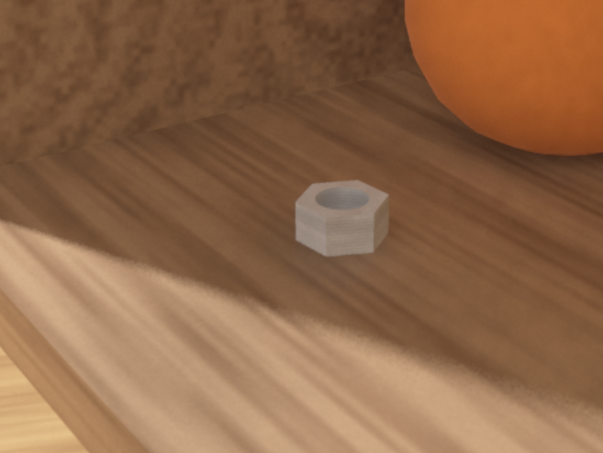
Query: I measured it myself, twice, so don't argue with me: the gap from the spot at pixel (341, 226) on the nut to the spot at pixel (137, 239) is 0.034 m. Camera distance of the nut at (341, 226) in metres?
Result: Depth: 0.198 m.
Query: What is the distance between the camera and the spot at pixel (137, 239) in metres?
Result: 0.207 m from the camera.
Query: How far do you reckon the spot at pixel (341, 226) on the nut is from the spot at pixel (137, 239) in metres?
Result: From what you told me, 0.034 m.
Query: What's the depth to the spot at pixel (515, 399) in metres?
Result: 0.164 m from the camera.
